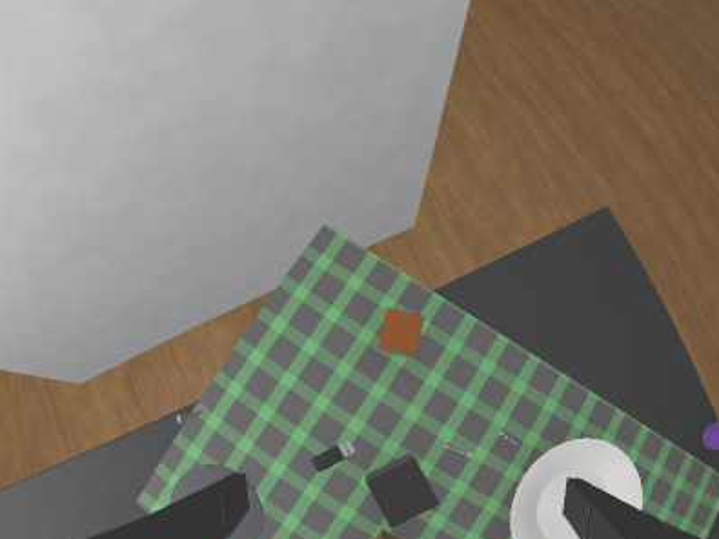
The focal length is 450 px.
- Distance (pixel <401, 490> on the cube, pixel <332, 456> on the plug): 0.077 m
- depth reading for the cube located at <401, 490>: 0.344 m
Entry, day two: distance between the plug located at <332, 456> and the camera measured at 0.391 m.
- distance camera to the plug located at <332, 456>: 0.391 m
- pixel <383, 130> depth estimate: 0.804 m
